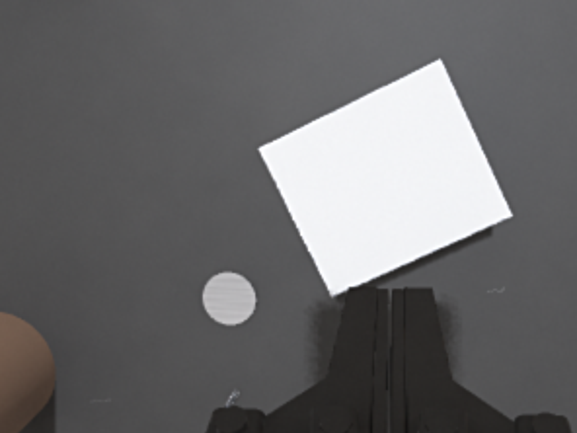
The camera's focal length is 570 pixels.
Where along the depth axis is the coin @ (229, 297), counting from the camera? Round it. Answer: 10 inches
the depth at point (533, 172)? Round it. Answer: 9 inches
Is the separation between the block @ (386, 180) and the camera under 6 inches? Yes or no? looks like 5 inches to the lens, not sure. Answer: no
